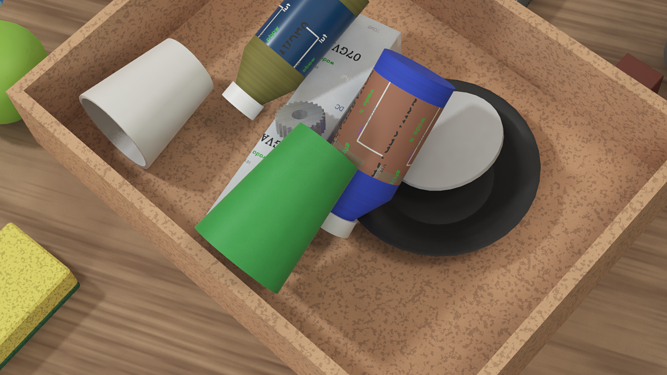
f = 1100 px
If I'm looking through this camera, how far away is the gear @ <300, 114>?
roughly 801 mm
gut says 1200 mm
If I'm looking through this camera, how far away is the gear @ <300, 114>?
roughly 801 mm
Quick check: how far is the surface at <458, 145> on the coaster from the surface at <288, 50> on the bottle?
roughly 141 mm
